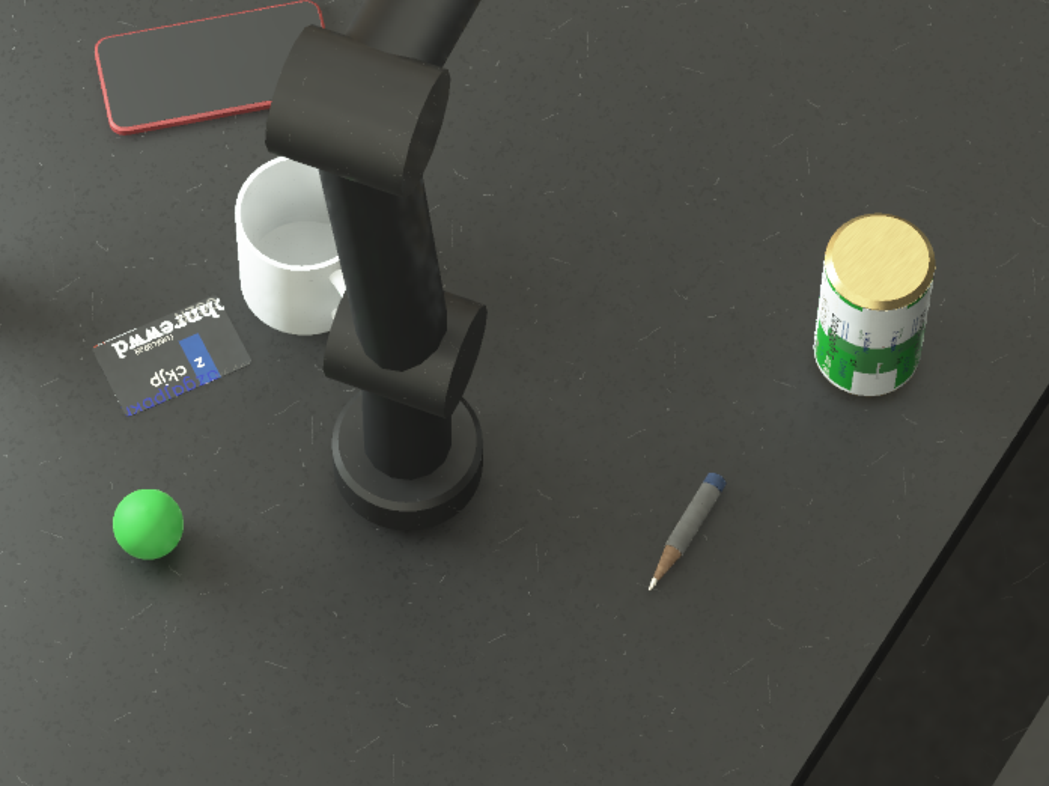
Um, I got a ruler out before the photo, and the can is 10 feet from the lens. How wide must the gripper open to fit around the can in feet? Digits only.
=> 0.2
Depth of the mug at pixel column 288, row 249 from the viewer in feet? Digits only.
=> 10.5
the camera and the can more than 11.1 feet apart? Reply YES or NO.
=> NO
